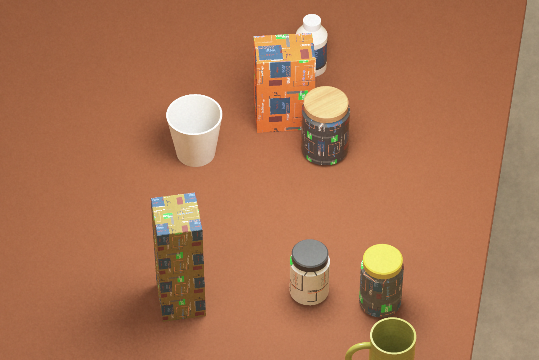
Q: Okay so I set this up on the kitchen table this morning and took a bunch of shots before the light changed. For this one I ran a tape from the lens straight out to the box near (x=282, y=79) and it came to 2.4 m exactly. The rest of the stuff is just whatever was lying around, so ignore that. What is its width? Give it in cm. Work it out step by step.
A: Distance from the camera = 240.0 cm (your figure)
Endpoints: (254, 83), (315, 82)
Size in the image = sqrt((315 - 254)^2 + (83 - 82)^2) = 61 px
Focal length ≈ 1960 px
True size = distance from the camera * size in the image / focal length = 240.0 * 61 / 1960 = 7.5 cm
